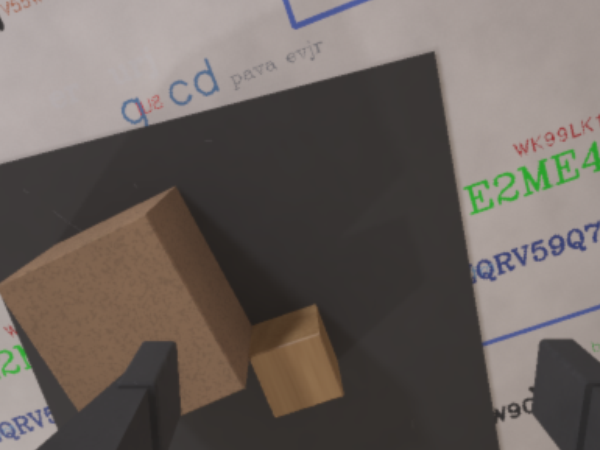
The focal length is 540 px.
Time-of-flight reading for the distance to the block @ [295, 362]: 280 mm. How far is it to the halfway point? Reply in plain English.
It works out to 140 mm.
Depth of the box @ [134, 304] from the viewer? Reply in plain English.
The camera is 240 mm from the box @ [134, 304].
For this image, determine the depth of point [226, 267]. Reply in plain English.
307 mm.
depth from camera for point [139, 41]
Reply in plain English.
That's 278 mm.
